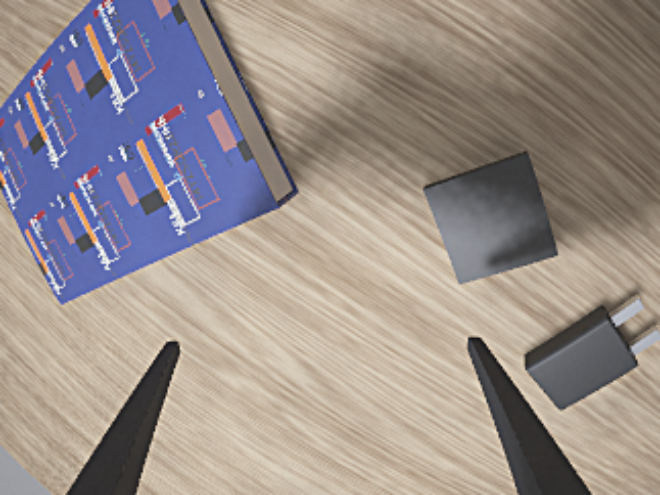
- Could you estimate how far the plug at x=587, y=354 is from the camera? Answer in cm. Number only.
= 18.3
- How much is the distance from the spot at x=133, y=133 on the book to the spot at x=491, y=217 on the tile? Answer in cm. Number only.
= 17
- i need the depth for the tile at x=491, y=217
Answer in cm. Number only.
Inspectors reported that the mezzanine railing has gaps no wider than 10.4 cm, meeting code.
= 18.1
